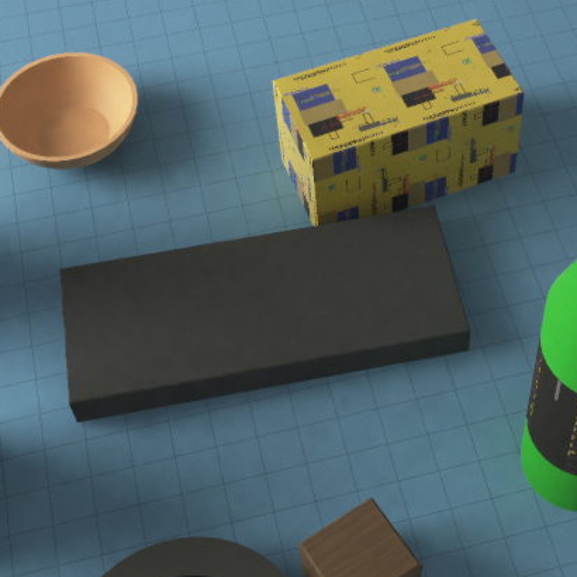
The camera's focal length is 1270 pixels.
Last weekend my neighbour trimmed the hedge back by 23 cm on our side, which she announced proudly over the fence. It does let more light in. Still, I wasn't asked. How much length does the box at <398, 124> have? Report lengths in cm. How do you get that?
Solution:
Depth: about 71.8 cm
Opposite edges: (284, 161), (521, 89)
Size in the image = sqrt((521 - 284)^2 + (161 - 89)^2) = 248 px
Physical size = depth * size in the image / focal length = 71.8 * 248 / 1270 = 14.0 cm
